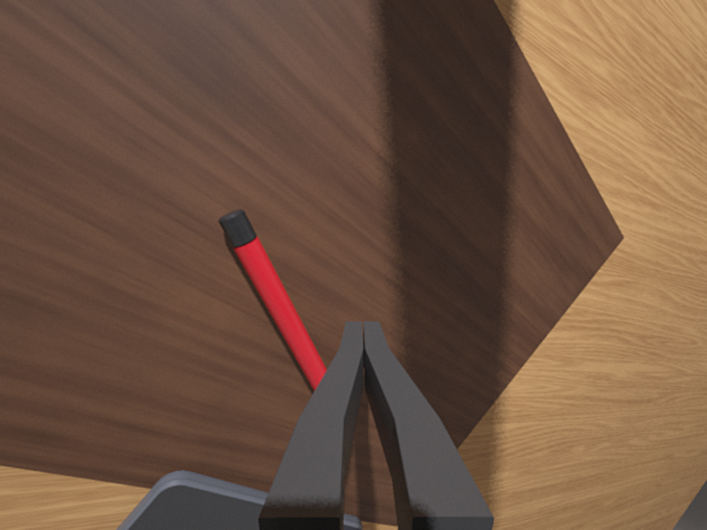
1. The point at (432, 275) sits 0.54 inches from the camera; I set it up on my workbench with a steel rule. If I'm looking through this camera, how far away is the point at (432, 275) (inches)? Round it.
Roughly 7 inches. The 0.54 inches figure must have the wrong number or unit.
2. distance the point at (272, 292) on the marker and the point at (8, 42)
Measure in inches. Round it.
5 inches.
